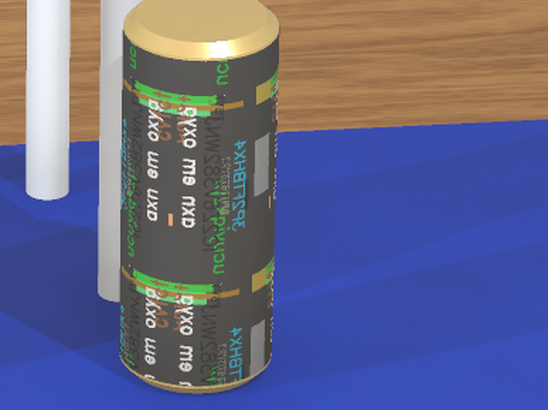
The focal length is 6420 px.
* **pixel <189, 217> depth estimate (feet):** 7.2
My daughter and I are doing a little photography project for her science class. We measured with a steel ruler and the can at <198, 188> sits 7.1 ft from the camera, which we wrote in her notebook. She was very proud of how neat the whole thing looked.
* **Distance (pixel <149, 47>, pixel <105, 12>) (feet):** 0.2
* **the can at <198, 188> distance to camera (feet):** 7.1
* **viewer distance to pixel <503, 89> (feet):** 8.5
